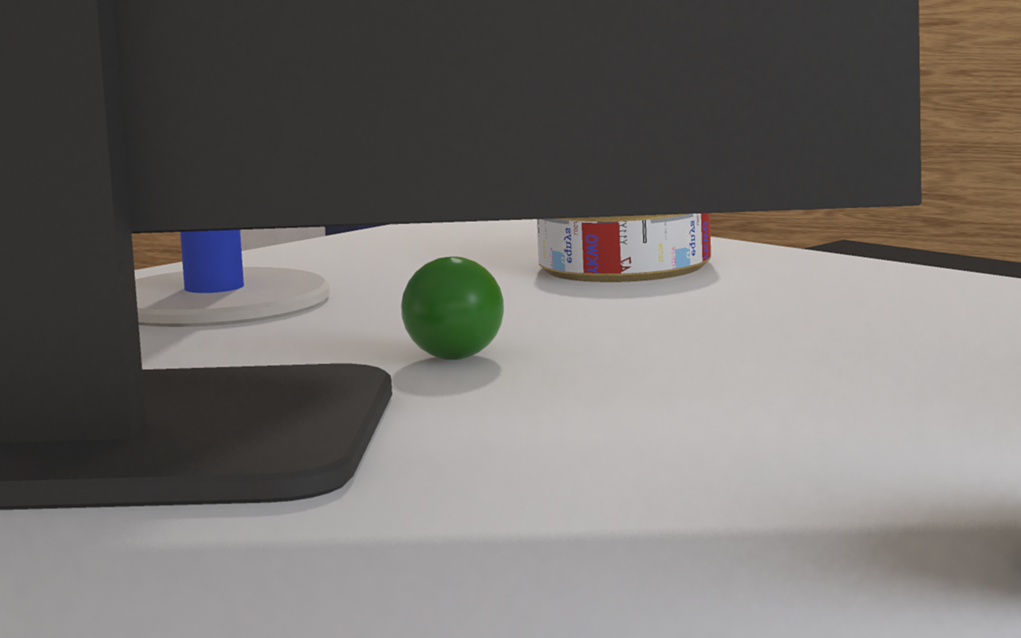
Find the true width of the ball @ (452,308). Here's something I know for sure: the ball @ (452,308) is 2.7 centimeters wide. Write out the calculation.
Actual span = 2.7 cm (your figure)
No estimate is needed, so the answer is 2.7 cm.
